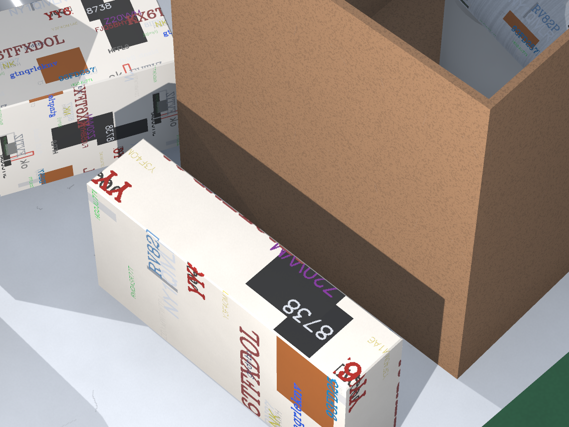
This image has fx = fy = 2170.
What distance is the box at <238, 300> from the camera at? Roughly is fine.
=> 41 inches
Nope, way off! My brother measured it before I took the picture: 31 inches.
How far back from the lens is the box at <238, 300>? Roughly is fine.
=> 31 inches
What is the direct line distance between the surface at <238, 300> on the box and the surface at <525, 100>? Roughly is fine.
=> 5 inches
